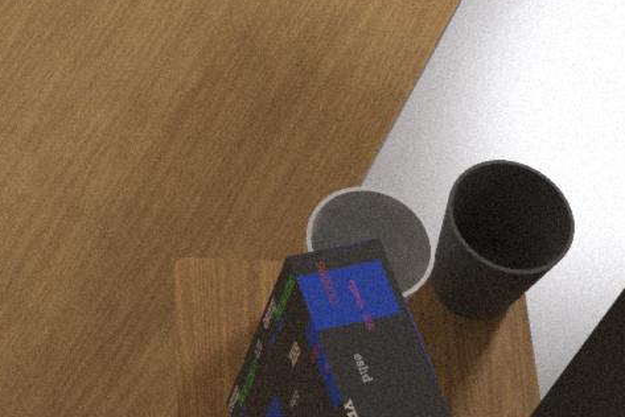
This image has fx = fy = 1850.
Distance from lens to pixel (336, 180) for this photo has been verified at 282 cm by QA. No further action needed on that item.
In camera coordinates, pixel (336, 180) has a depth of 282 cm.
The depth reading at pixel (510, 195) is 166.2 cm.
